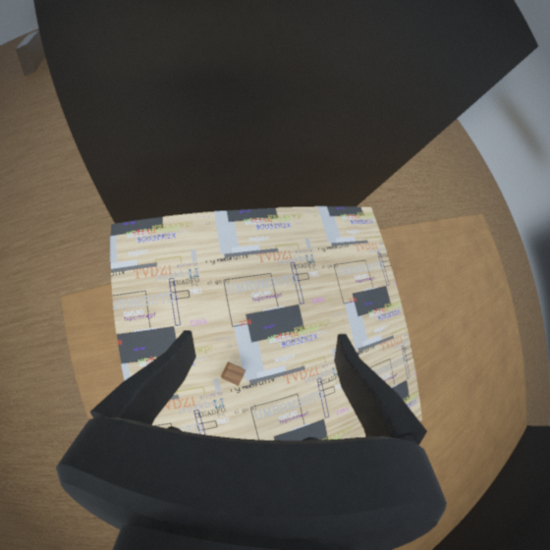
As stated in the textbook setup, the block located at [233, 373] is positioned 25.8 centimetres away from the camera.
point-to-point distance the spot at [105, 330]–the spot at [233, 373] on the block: 15.6 centimetres
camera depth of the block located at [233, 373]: 25.8 centimetres
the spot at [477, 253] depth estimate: 51.2 centimetres
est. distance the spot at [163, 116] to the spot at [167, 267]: 30.6 centimetres
